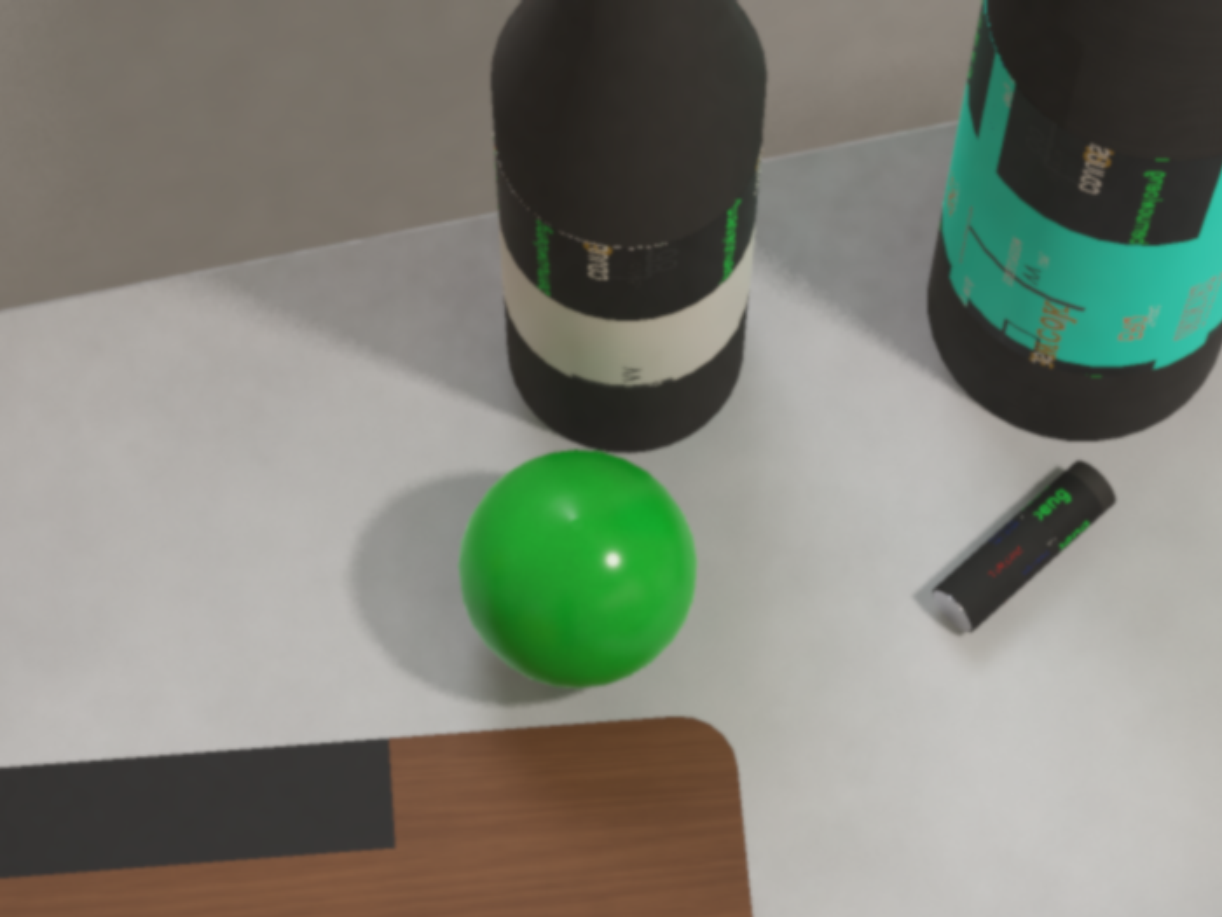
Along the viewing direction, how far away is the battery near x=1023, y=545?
86 centimeters.
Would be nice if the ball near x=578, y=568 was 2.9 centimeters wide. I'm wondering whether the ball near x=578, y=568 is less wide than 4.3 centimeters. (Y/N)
N.
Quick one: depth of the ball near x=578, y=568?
81.4 centimeters.
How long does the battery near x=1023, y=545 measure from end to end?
5.2 centimeters.
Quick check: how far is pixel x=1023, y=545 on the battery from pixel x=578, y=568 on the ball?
11.7 centimeters.
